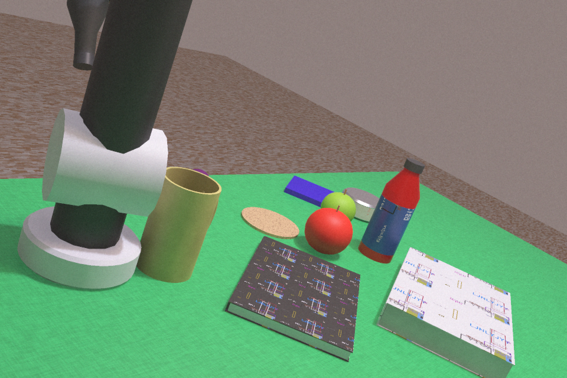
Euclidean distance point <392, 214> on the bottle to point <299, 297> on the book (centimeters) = 27
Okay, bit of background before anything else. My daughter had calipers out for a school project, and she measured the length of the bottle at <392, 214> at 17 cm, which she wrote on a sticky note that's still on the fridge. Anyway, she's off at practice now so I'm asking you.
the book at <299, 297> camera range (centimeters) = 77
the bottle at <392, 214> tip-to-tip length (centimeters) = 17
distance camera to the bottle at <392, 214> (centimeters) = 98
